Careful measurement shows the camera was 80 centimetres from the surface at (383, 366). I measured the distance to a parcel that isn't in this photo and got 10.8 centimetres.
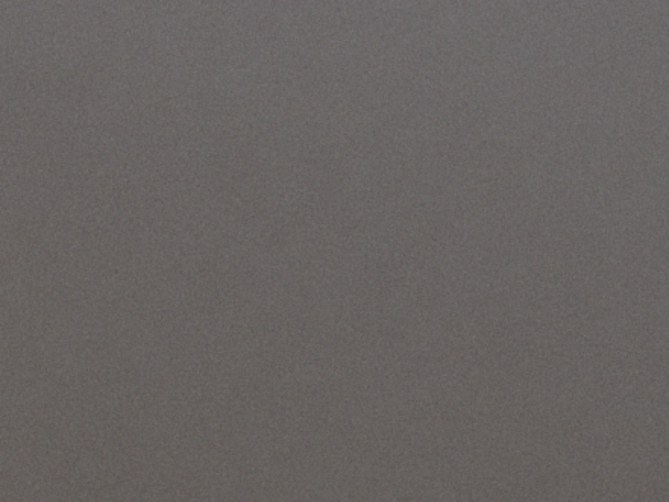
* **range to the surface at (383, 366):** 80 centimetres
